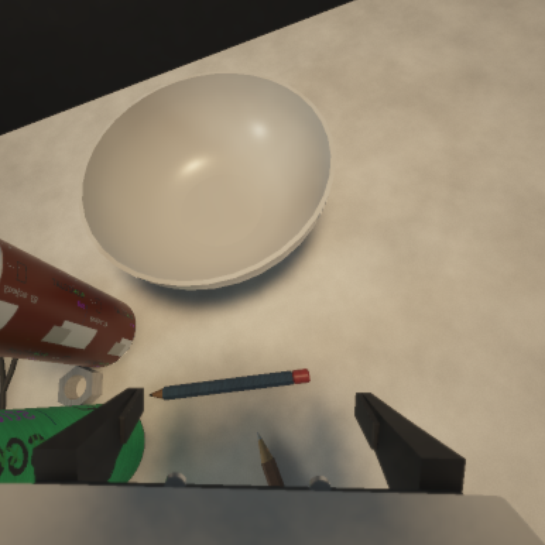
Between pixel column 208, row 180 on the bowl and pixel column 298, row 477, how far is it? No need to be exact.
Roughly 24 centimetres.
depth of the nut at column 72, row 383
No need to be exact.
It's 23 centimetres away.
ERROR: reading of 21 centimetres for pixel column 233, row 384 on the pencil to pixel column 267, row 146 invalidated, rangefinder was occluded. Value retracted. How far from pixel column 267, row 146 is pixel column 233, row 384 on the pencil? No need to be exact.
About 20 centimetres, straight-line.
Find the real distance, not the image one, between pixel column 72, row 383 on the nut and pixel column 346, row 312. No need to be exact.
The distance is about 21 centimetres.
